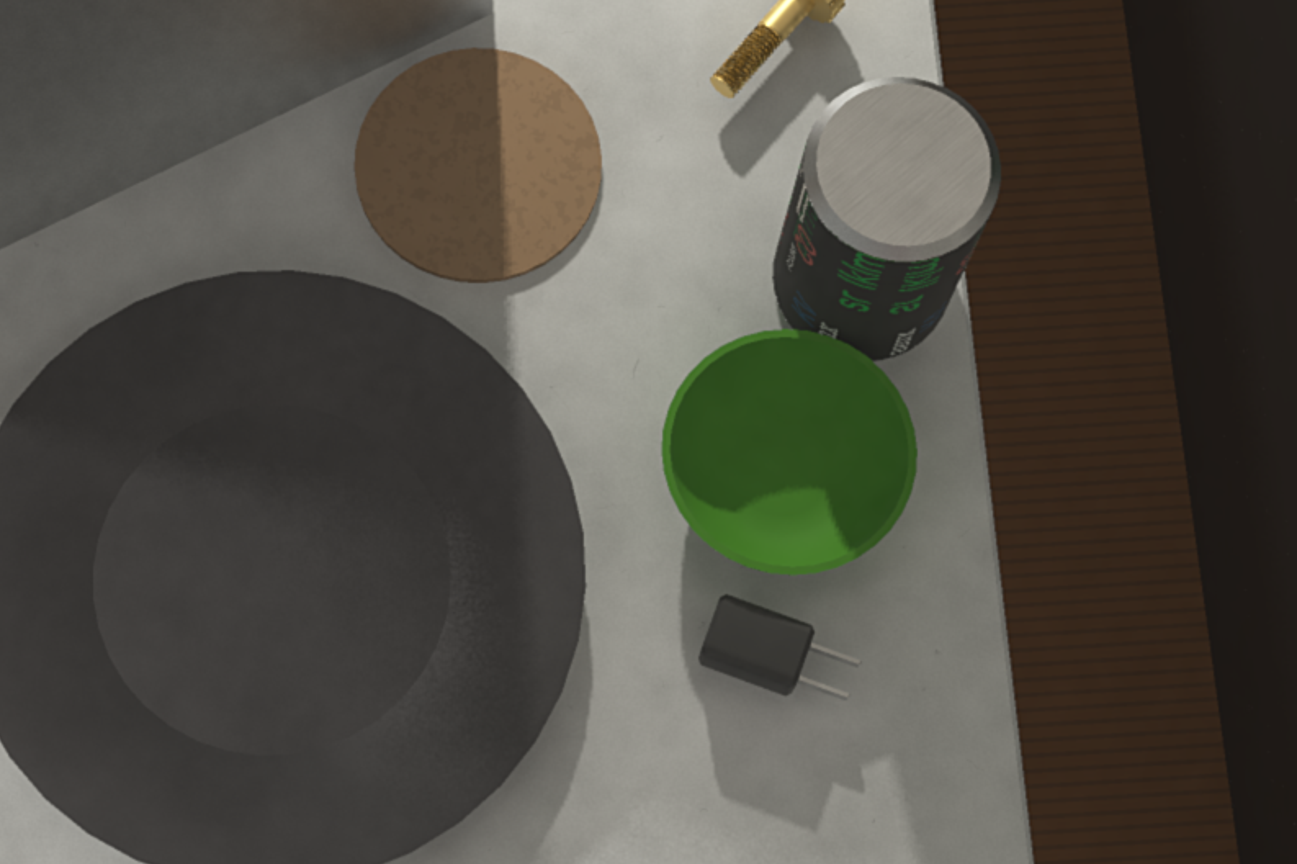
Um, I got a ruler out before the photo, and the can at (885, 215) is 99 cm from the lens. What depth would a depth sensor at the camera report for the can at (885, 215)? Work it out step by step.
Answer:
Depth ≈ 99.0 cm, as given
There's nothing to calculate: the depth is 99.0 cm.
